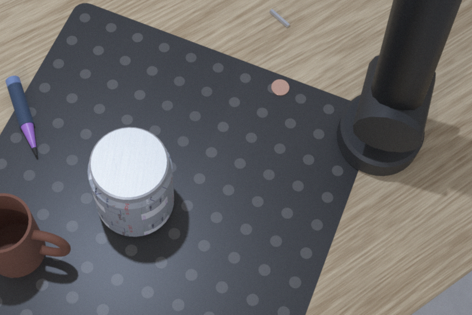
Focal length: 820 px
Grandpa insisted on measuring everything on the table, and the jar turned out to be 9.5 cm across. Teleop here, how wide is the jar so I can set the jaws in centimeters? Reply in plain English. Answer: Using the given value, 9.5 centimeters.
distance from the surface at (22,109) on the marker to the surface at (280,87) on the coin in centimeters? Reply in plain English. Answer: Straight line: 34.7 centimeters.
